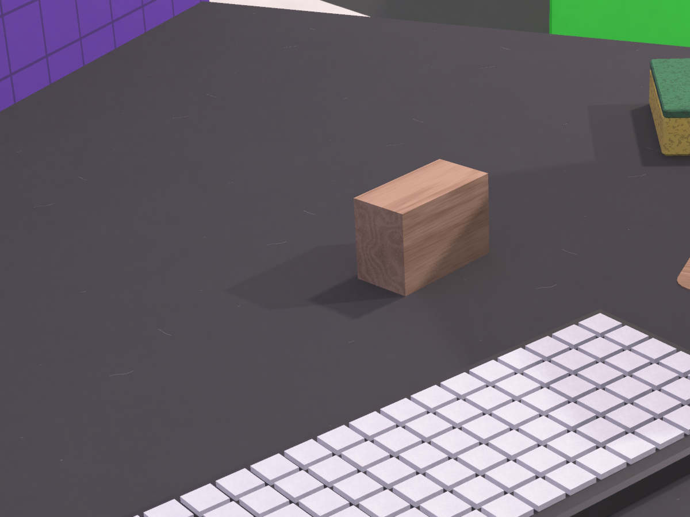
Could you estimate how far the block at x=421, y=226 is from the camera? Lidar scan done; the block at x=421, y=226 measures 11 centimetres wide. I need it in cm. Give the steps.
Real span = 11.0 cm, as given
Edges: (357, 257), (488, 197)
Span in pixels = sqrt((488 - 357)^2 + (257 - 197)^2) = 144 px
Focal length ≈ 1650 px
Depth = focal length * real span / span in pixels = 1650 * 11.0 / 144 = 126.0 cm
